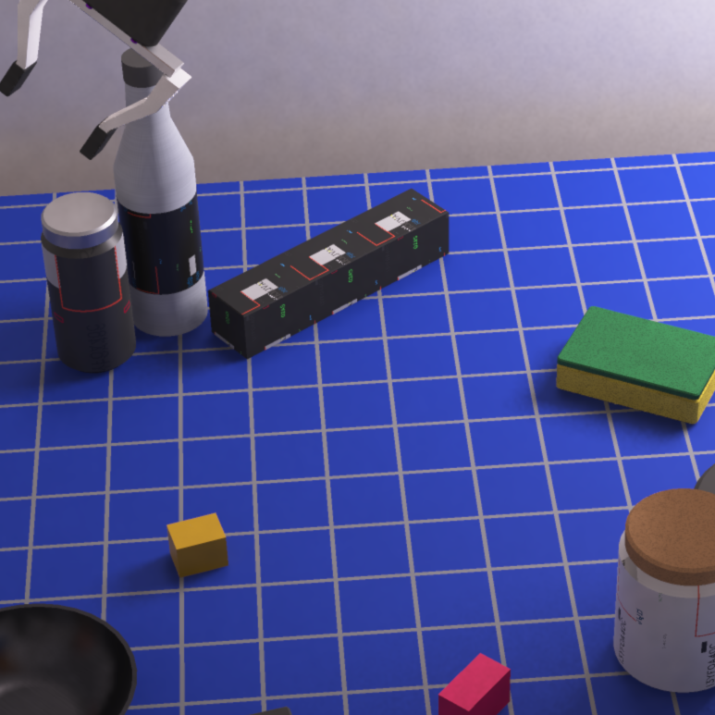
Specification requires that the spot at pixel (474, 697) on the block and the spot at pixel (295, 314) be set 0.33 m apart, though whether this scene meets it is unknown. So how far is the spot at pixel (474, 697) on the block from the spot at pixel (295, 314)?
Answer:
That's roughly 0.43 m.
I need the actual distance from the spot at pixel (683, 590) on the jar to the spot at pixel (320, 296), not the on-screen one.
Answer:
I'd say 0.47 m.
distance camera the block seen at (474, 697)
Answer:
About 1.42 m.
